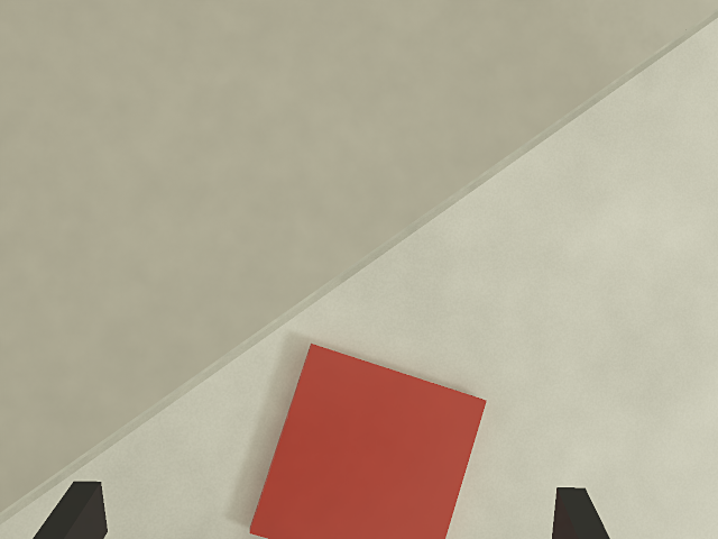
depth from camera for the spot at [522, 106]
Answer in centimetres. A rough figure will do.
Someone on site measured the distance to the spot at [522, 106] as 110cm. 110cm.
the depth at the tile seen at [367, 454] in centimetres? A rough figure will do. 21cm.
